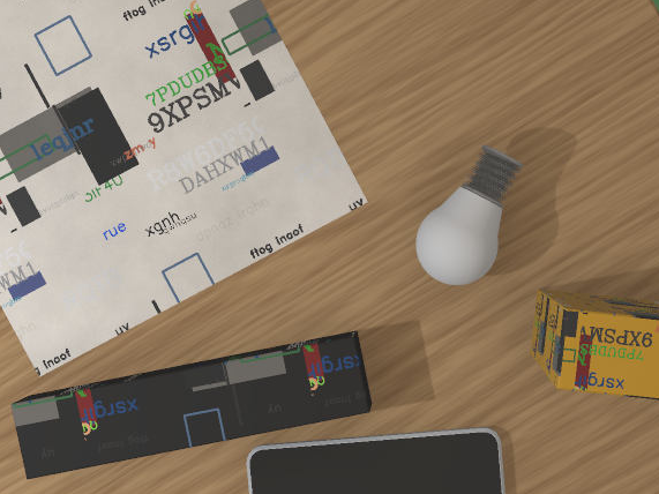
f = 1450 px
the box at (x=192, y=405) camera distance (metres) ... 0.778
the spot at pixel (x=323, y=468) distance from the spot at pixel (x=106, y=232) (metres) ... 0.179
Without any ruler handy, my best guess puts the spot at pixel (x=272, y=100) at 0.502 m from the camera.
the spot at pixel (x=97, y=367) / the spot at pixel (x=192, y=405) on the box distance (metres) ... 0.073
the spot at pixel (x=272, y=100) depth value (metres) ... 0.809
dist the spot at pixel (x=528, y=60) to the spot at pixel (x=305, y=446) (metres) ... 0.247
